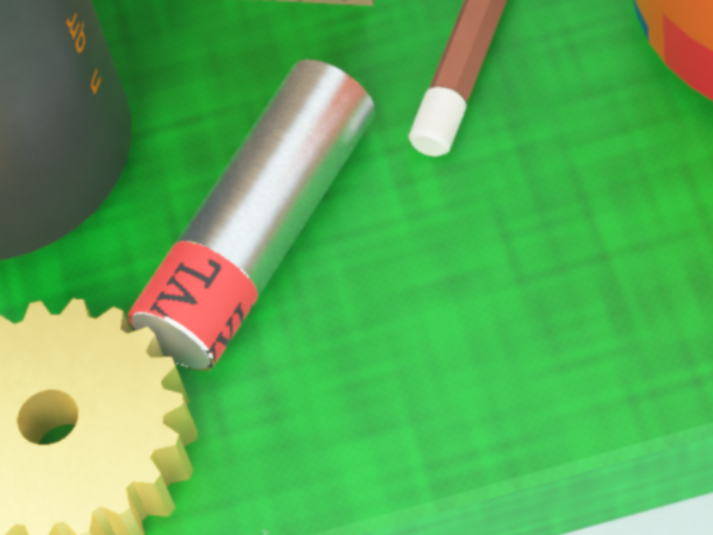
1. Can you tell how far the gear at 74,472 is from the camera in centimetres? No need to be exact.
48 centimeters.
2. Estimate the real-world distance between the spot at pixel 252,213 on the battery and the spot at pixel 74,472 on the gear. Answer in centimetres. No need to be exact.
7 centimeters.
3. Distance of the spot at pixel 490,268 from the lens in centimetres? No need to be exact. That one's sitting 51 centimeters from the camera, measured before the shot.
51 centimeters.
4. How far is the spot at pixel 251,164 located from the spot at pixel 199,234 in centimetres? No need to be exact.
2 centimeters.
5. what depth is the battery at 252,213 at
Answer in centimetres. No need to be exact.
50 centimeters.
